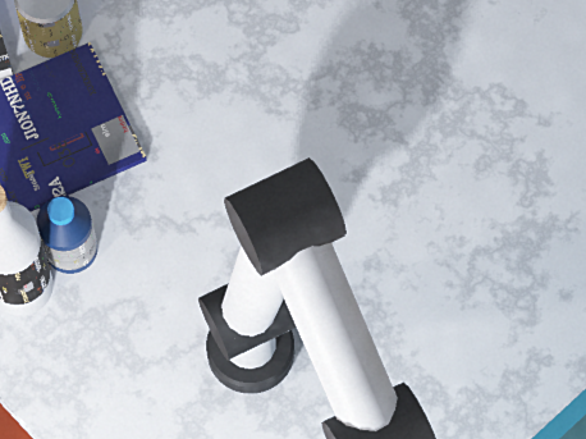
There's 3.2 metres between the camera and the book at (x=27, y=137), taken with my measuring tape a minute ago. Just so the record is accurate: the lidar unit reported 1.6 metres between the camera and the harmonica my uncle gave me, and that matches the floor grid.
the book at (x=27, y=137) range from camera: 3.2 metres
